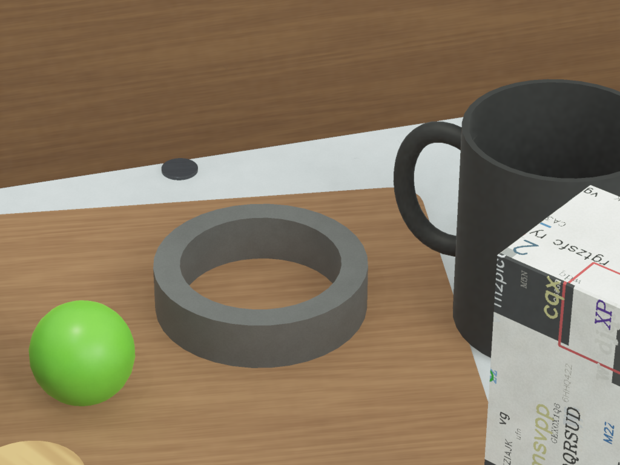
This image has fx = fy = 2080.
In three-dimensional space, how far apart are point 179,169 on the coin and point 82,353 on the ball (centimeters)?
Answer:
21.5 centimeters
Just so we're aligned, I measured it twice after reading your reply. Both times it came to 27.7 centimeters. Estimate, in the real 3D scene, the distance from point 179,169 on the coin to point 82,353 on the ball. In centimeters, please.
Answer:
27.7 centimeters
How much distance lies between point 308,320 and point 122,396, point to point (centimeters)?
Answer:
11.6 centimeters
